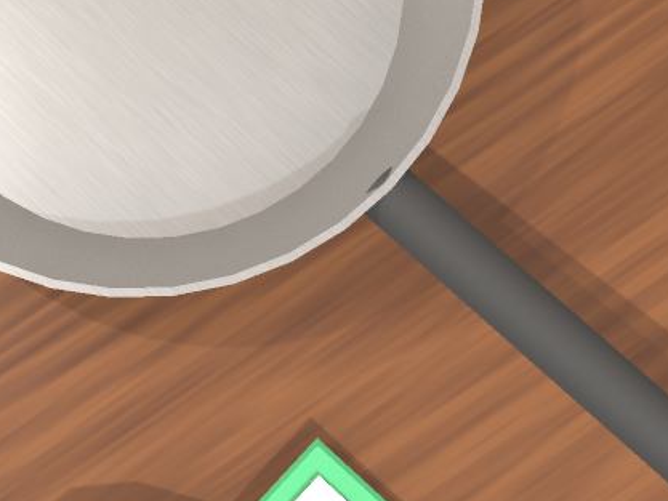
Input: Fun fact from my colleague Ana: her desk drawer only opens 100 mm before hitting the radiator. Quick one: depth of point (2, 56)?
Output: 761 mm
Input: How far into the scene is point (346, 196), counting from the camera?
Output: 724 mm
